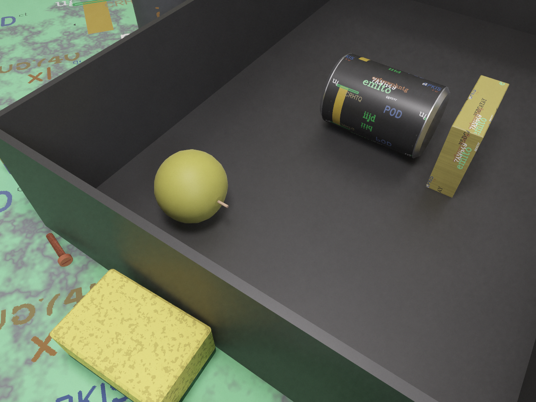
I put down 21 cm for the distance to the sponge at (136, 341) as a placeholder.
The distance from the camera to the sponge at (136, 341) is 28 cm.
